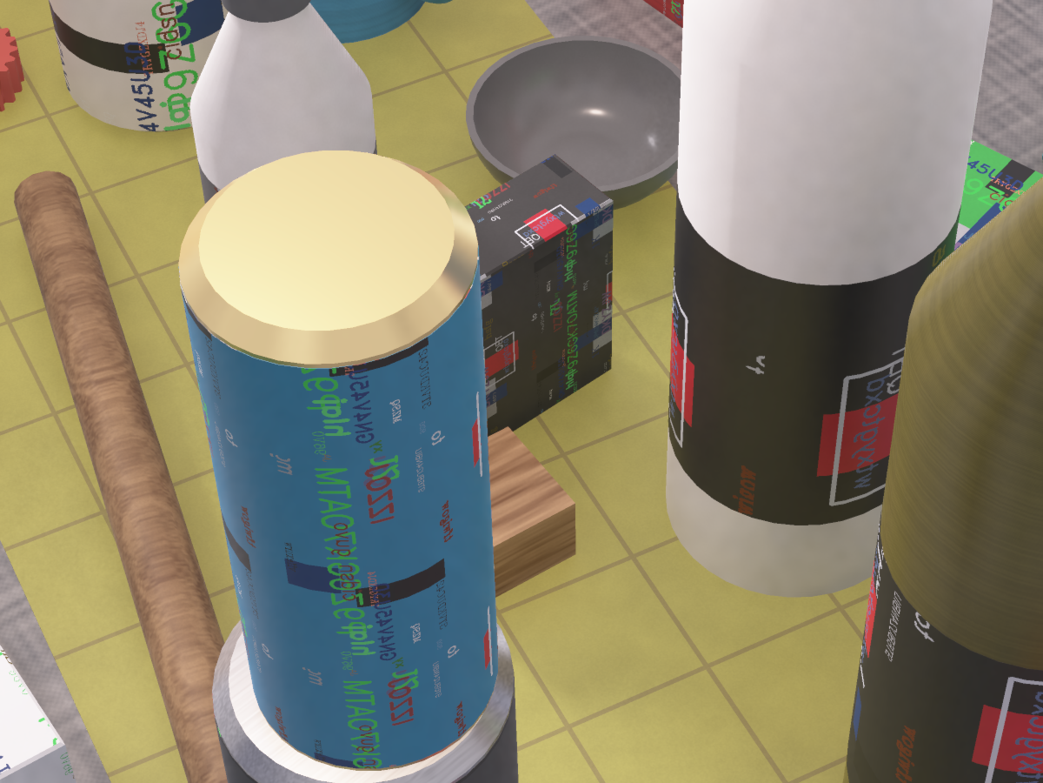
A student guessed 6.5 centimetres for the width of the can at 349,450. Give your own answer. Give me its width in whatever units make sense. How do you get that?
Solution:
Depth ~ 45.7 cm
Edges: (216, 484), (486, 436)
Apparent size = sqrt((486 - 216)**2 + (484 - 436)**2) = 274 px
Focal length ~ 2430 px
Actual size = depth * apparent size / focal length = 45.7 * 274 / 2430 = 5.2 cm
